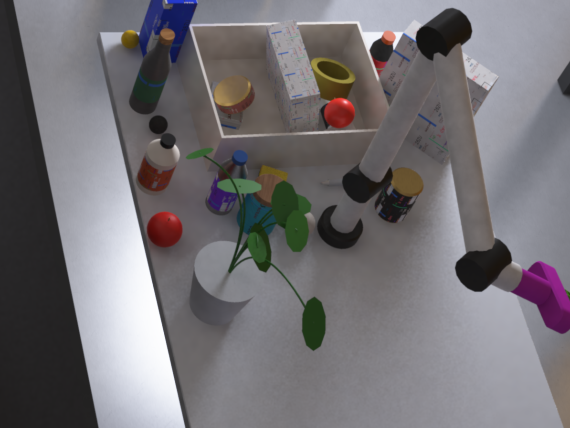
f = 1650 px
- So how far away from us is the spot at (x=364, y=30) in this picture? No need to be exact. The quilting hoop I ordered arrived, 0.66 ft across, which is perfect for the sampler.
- 17 ft
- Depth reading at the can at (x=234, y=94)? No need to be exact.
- 11 ft
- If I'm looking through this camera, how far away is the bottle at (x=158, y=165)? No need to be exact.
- 11 ft
